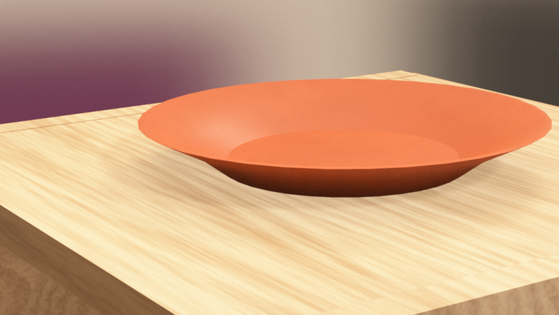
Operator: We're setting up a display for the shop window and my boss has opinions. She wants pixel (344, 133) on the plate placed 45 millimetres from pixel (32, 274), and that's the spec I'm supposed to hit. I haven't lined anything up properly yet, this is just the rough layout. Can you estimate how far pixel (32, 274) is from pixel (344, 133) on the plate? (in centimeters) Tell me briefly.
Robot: roughly 18.1cm
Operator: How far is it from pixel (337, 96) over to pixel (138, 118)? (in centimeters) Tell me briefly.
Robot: My estimate is 10.6cm.
